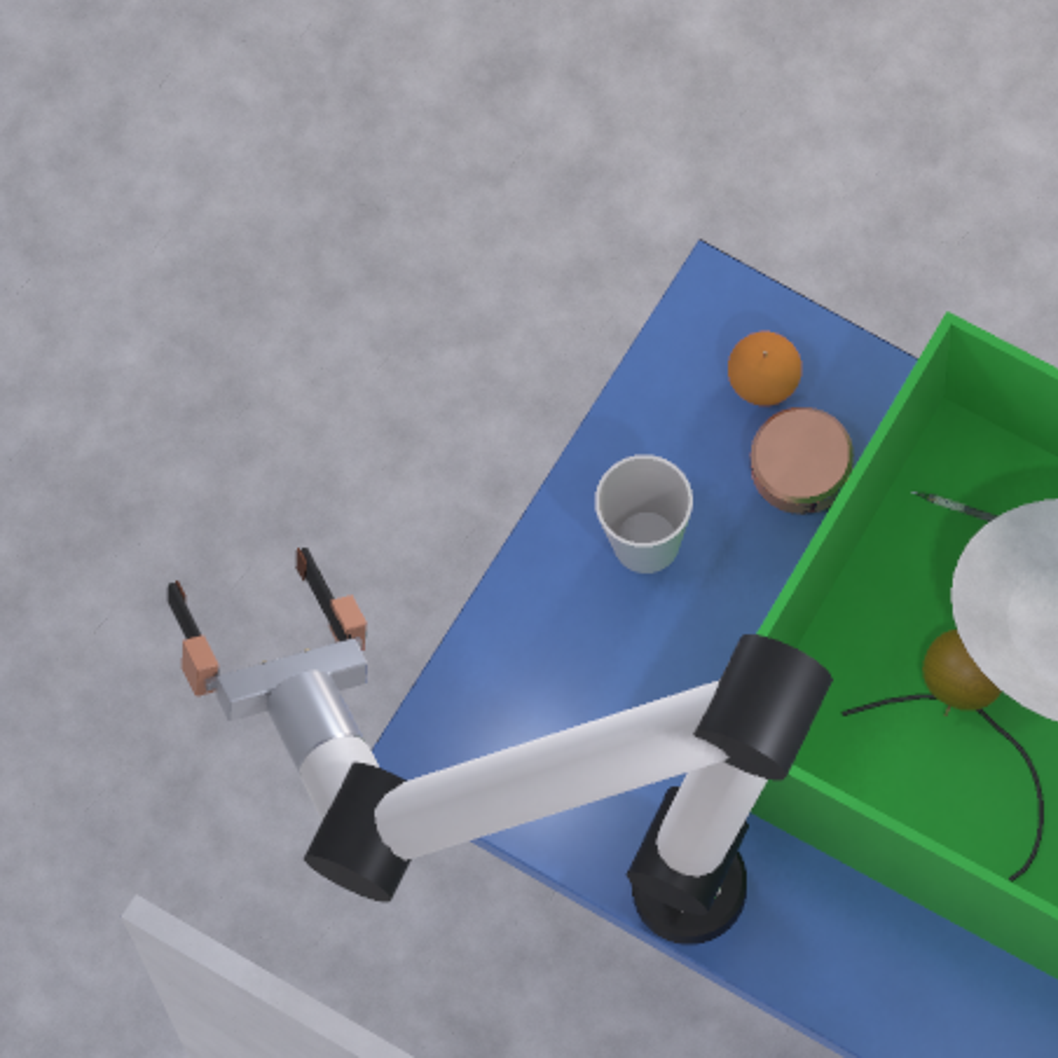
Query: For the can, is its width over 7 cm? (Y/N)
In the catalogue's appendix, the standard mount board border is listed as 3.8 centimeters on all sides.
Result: Y.
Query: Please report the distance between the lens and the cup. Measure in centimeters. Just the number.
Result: 407
